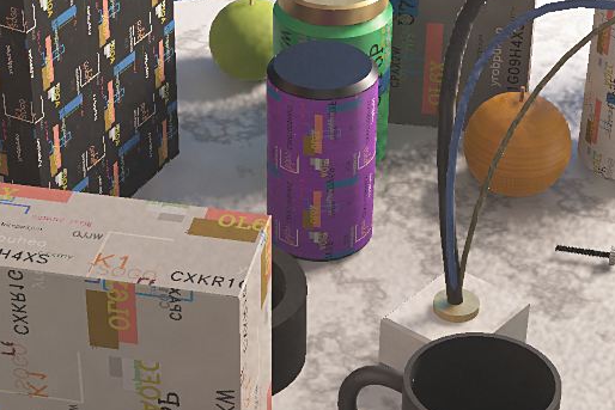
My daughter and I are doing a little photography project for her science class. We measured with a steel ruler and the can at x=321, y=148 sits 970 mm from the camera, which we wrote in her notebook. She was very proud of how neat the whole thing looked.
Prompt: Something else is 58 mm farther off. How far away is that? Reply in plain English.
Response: That comes to 1028 mm.

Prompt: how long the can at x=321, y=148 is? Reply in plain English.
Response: 126 mm end to end.

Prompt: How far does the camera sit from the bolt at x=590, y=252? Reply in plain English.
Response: The depth is 1017 mm.

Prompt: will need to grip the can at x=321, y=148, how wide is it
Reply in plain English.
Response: 61 mm

